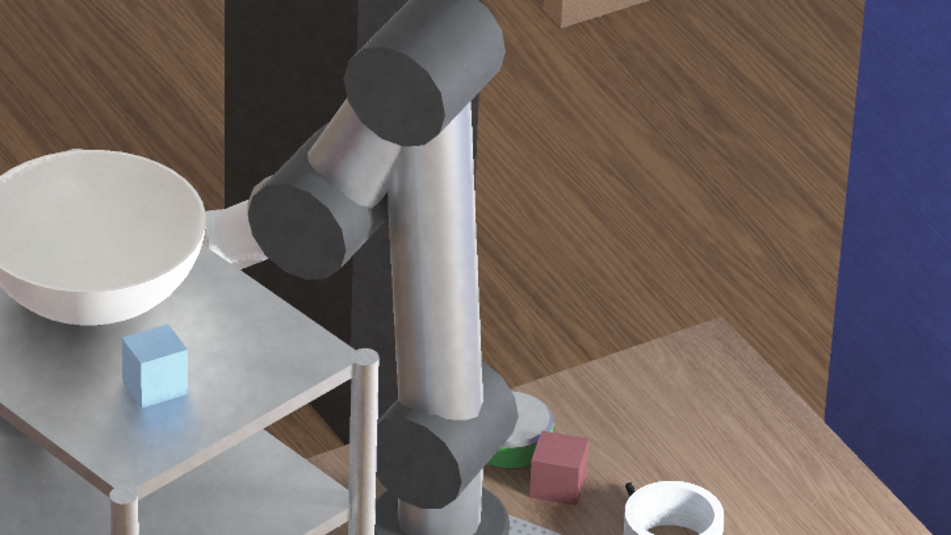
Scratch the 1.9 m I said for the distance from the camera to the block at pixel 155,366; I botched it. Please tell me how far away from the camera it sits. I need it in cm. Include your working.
Real size: about 5.6 cm
Opposite edges: (122, 375), (187, 356)
Apparent size = sqrt((187 - 122)^2 + (375 - 356)^2) = 68 px
Focal length: about 5020 px
Distance = focal length * real size / apparent size = 5020 * 5.6 / 68 = 413.4 cm
